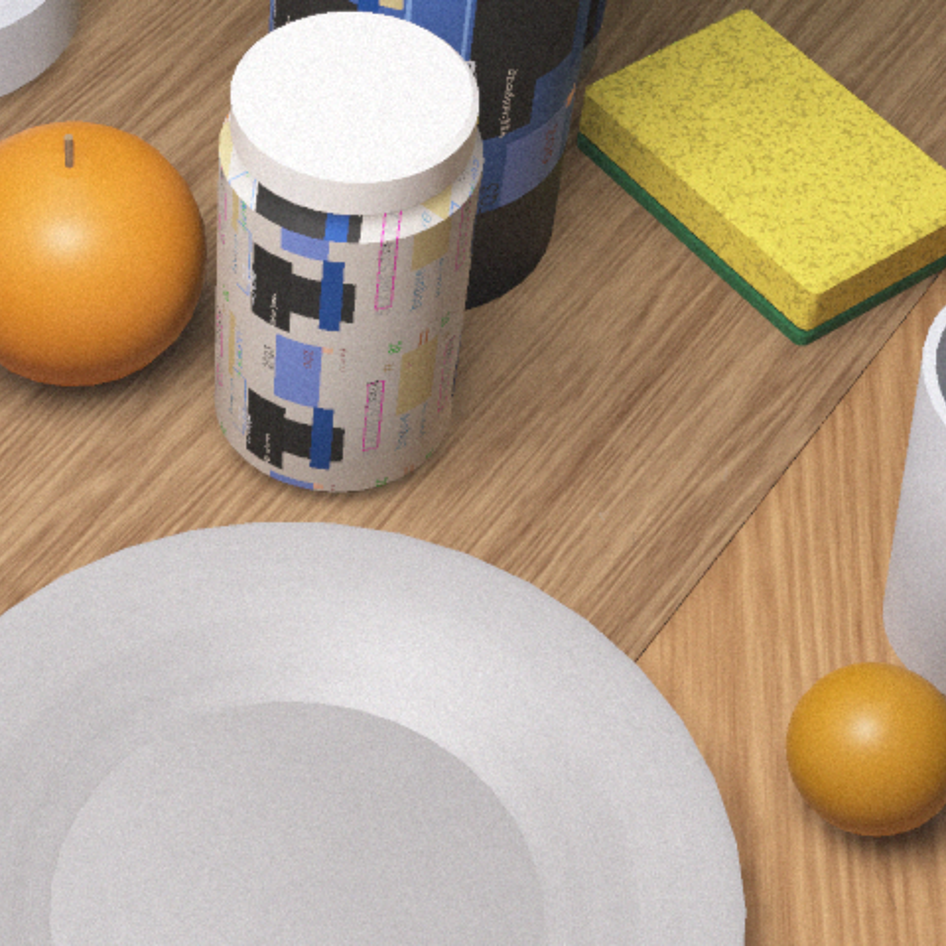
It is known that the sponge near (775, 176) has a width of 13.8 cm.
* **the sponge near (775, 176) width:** 13.8 cm
